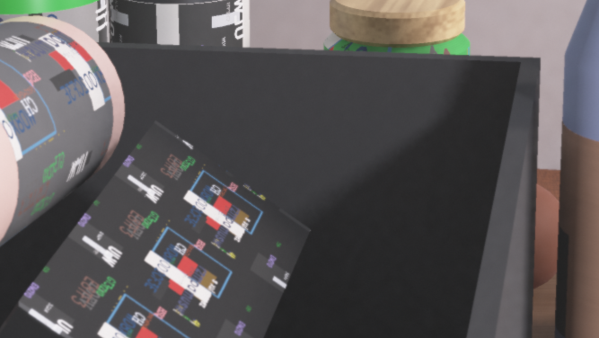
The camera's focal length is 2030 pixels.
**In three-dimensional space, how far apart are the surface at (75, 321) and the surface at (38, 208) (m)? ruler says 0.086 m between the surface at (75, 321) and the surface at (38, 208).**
0.086

